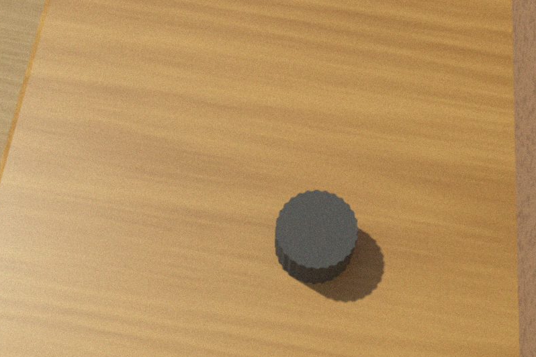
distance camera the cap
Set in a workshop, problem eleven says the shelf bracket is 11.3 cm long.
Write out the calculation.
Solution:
True span ≈ 1.7 cm
Endpoints: (275, 233), (356, 240)
Span in the image = √((356 - 275)² + (240 - 233)²) = 81 px
Focal length ≈ 960 px
Depth = focal length × true span / span in the image = 960 × 1.7 / 81 = 20.1 cm
